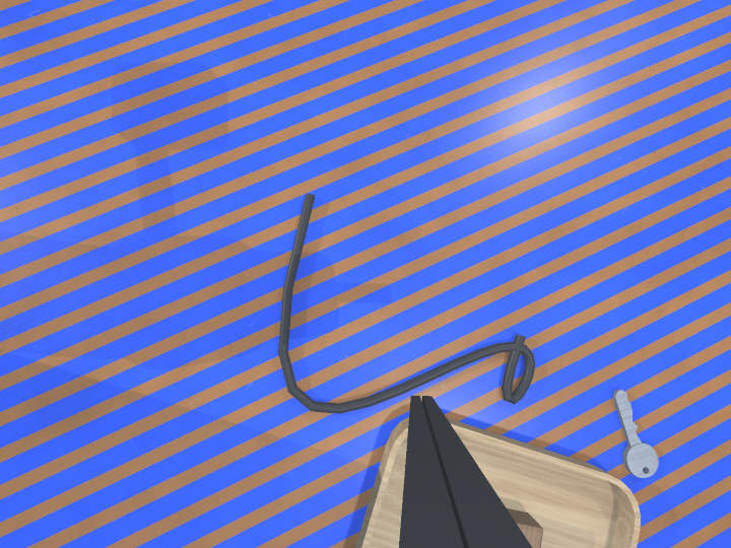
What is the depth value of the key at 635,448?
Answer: The key at 635,448 sits about 9.2 inches away.
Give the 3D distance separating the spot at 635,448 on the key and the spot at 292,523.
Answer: About 8.2 inches.
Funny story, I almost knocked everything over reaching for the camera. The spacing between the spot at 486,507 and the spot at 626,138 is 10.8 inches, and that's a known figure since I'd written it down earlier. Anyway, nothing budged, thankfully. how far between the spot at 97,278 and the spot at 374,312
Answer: 6.5 inches
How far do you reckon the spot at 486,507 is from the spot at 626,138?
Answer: The answer is 10.8 inches.
